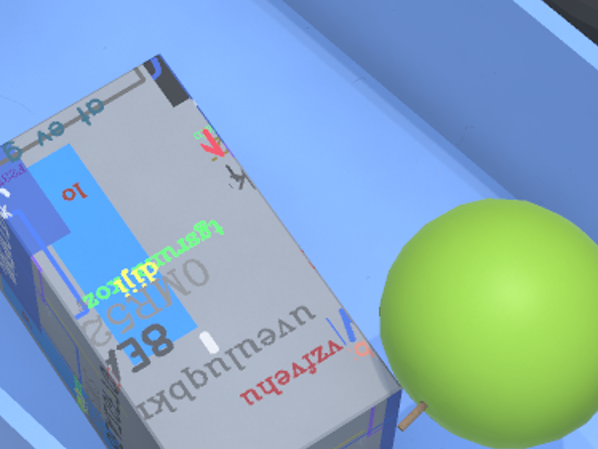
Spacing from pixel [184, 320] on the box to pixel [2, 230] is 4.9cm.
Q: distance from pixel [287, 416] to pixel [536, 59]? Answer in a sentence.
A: The 3D distance between pixel [287, 416] and pixel [536, 59] comes to 9.7cm.
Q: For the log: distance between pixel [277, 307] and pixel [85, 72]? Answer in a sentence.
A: The vector from pixel [277, 307] to pixel [85, 72] has a length of 11.5cm.
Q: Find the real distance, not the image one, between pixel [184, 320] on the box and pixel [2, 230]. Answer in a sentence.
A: A straight line from pixel [184, 320] on the box to pixel [2, 230] would be 4.9cm long.
